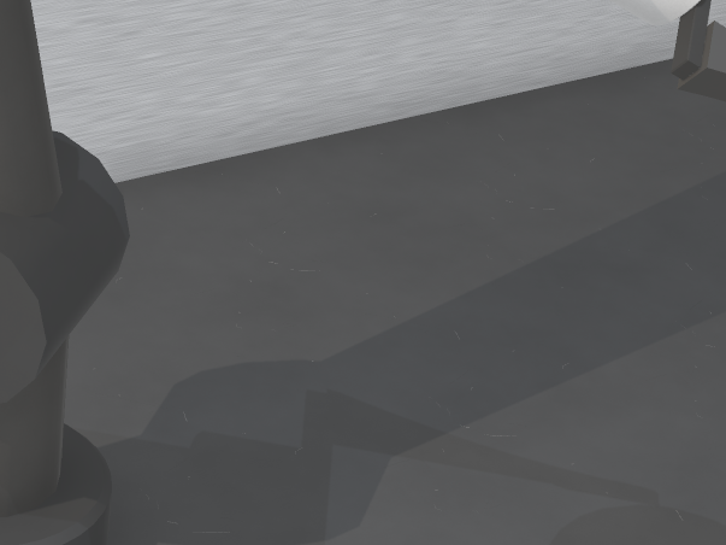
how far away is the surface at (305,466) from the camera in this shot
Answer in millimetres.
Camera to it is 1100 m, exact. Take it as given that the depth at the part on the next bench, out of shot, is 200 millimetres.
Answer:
About 1061 millimetres, going by the photo. Is 1100 m a typo?
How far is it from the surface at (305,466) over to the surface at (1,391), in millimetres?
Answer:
232 millimetres
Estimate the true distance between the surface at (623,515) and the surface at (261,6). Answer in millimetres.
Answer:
431 millimetres
